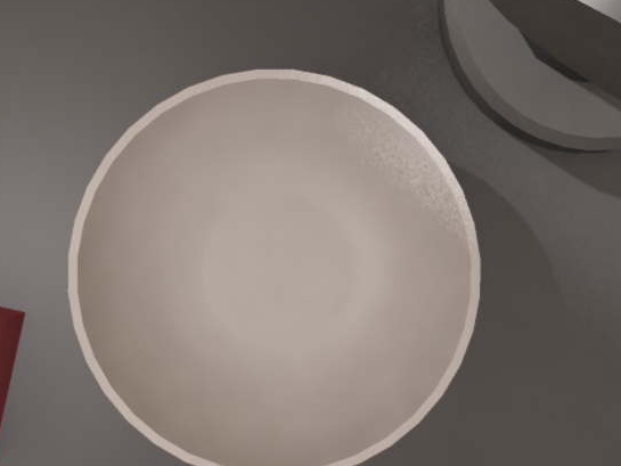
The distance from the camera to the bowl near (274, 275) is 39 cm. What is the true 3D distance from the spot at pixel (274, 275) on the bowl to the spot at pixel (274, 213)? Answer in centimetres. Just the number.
1.7

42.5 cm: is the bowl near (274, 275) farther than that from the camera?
No

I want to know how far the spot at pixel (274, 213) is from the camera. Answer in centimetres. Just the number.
39

